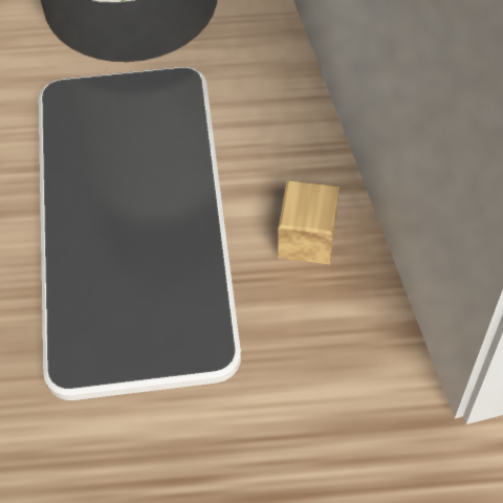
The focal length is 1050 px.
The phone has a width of 0.077m.
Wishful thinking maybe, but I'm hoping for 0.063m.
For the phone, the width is 0.077m.
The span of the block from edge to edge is 0.023m.
